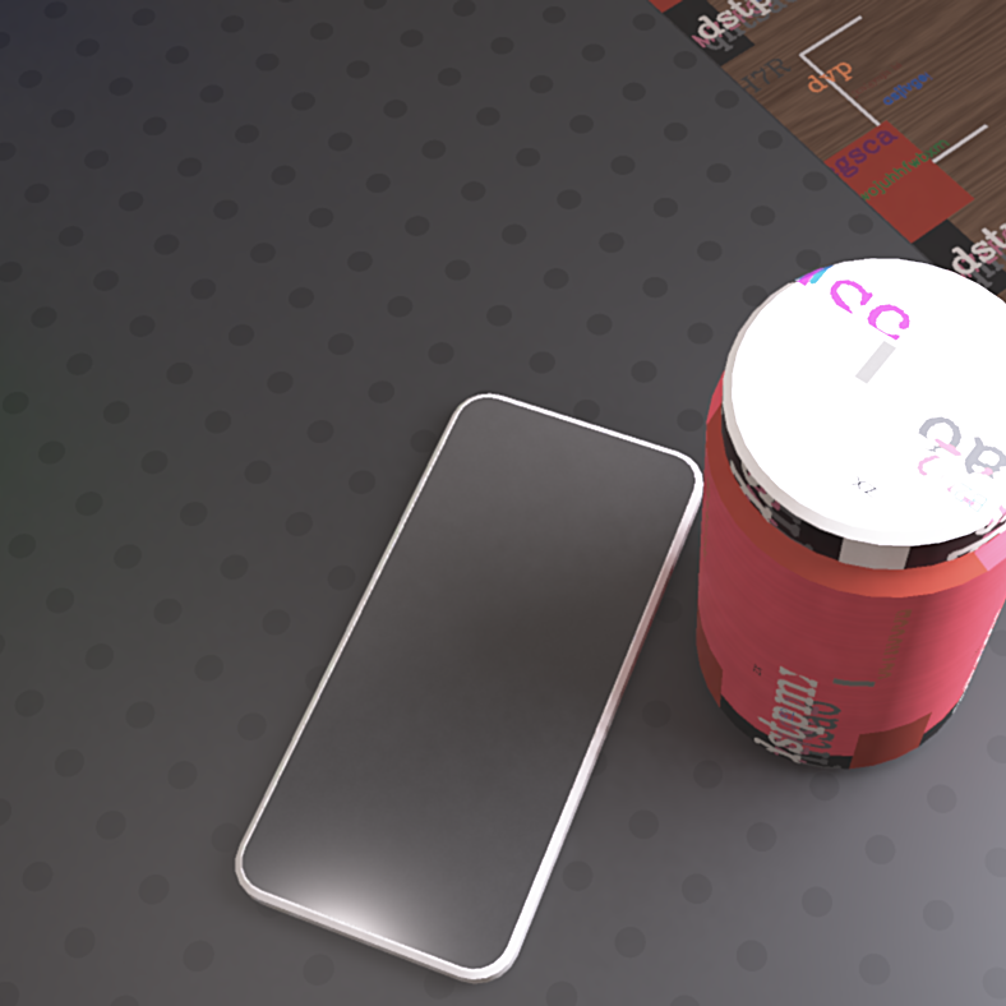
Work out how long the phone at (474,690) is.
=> About 157 mm.
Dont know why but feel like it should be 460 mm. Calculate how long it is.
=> About 157 mm.
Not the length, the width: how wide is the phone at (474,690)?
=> About 77 mm.
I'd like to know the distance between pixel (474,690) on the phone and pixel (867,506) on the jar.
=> About 155 mm.
